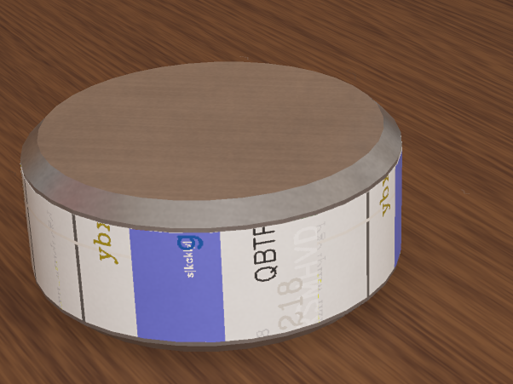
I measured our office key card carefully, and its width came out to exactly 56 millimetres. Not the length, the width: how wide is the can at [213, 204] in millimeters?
81
